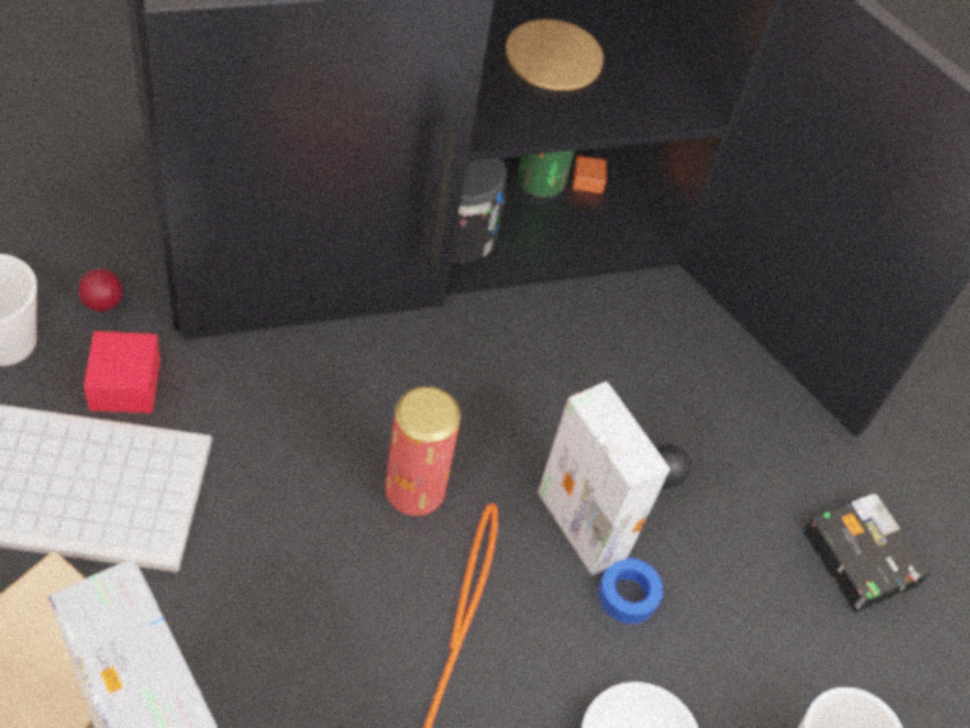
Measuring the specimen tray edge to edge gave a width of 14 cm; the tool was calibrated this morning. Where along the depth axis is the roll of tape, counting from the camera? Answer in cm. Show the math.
Actual size ≈ 5.0 cm
Edges: (604, 578), (657, 604)
Apparent size = √((657 − 604)² + (604 − 578)²) = 59 px
Focal length ≈ 1270 px
Depth = focal length × actual size ÷ apparent size = 1270 × 5.0 ÷ 59 = 107.6 cm
